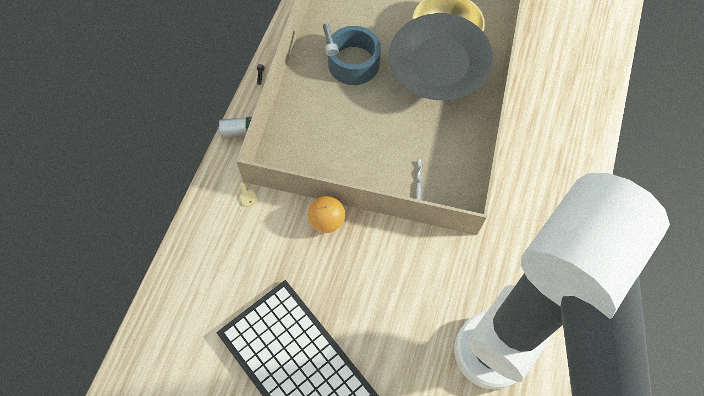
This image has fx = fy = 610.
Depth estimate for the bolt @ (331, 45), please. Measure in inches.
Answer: 41.8 in.
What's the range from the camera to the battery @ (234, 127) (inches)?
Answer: Maybe 41 in.
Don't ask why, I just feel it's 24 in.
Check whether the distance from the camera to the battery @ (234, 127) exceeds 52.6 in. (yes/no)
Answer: No.
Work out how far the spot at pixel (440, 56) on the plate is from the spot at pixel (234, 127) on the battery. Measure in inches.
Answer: approx 15 in
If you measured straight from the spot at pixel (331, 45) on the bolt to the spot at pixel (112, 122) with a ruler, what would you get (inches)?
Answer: About 41.7 in apart.
